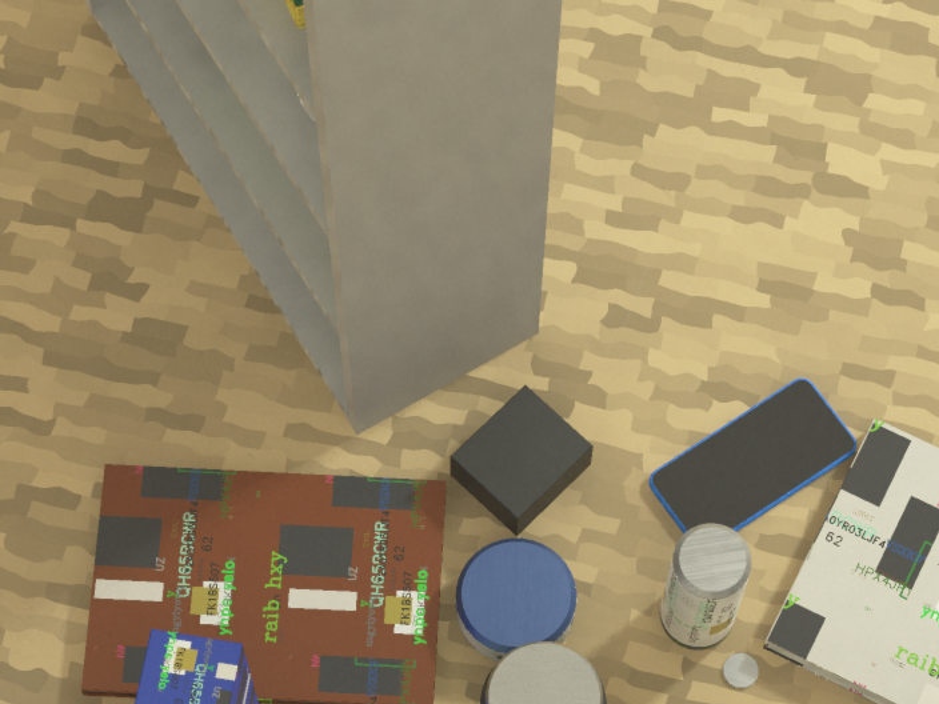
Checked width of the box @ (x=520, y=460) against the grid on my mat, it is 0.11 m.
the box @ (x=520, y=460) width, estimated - 0.11 m
